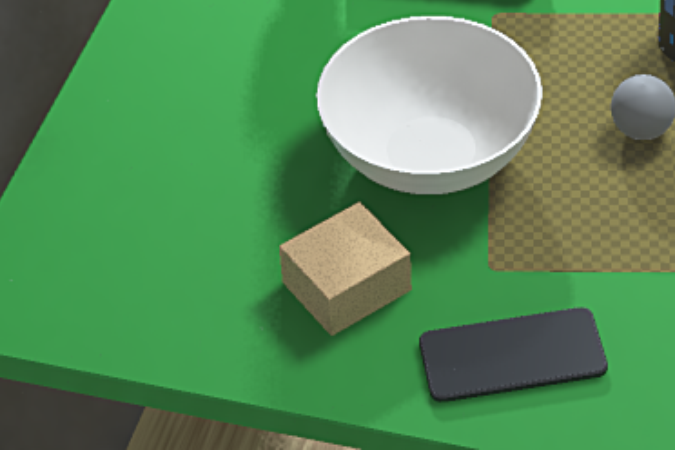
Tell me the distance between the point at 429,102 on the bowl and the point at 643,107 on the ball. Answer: 0.2 m.
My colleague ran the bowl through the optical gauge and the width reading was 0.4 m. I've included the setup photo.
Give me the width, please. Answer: 0.4 m.
